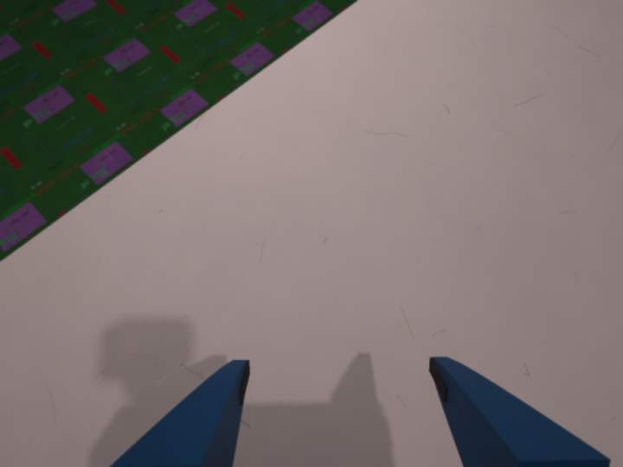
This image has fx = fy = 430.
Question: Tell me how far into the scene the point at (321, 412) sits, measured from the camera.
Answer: The depth at the point at (321, 412) is 9.4 in.

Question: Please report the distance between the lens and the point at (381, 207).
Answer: The distance from the camera to the point at (381, 207) is 11.3 in.

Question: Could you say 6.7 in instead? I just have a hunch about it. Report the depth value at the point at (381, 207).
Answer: The point at (381, 207) has a depth from the camera of 11.3 in.

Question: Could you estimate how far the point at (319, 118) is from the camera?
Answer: The distance between the lens and the point at (319, 118) is 12.3 in.

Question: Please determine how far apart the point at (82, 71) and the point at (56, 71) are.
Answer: The point at (82, 71) and the point at (56, 71) are 3.1 in apart.

